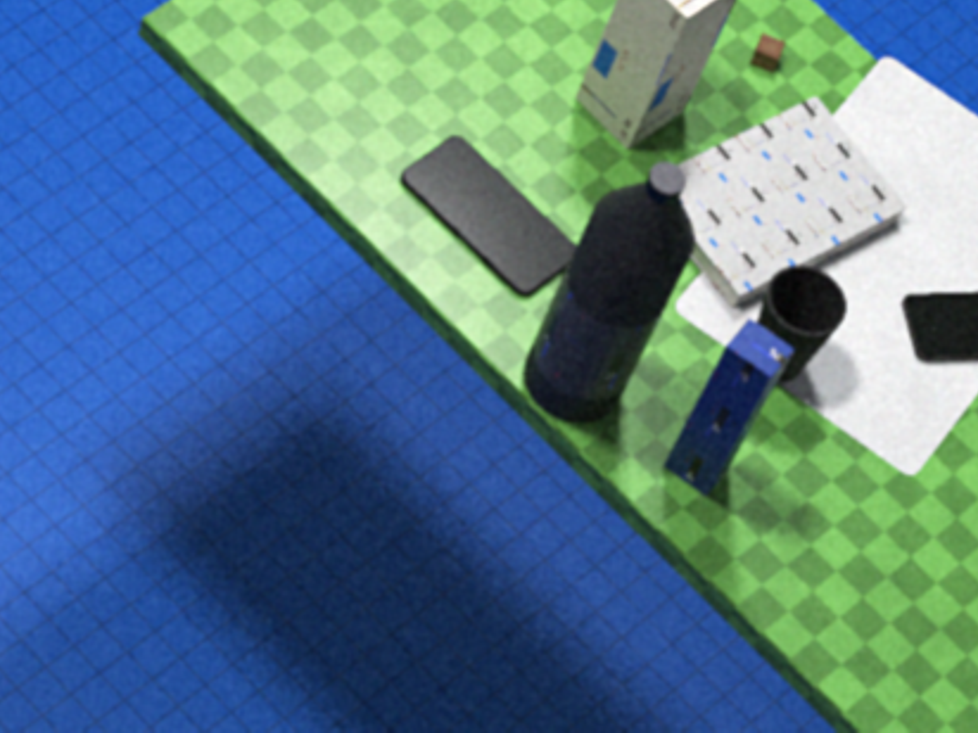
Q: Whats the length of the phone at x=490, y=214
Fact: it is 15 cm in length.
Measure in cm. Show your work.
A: Real size = 15.0 cm, as given
No estimate is needed, so the answer is 15.0 cm.
